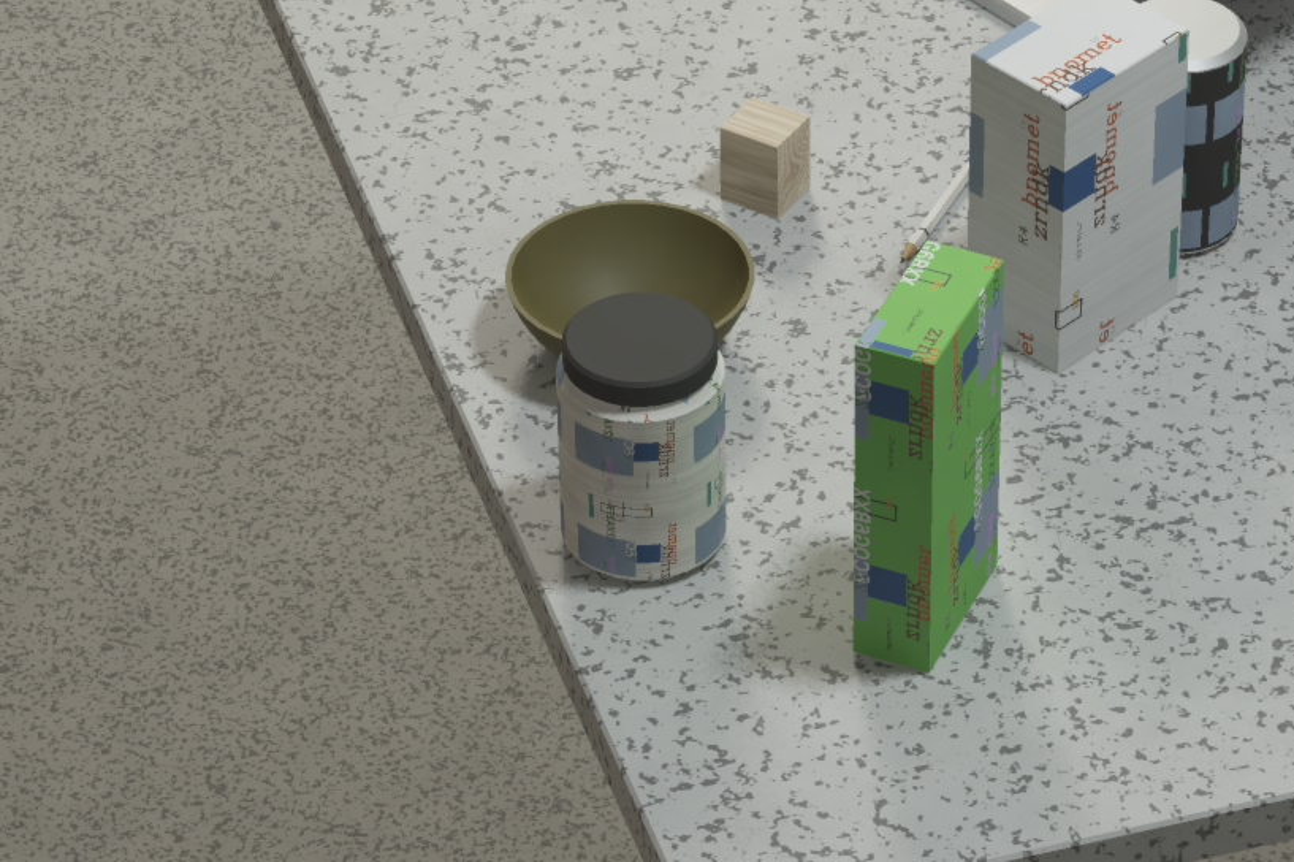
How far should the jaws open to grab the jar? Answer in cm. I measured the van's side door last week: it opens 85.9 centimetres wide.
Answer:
around 8 cm
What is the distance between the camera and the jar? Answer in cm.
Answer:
around 292 cm
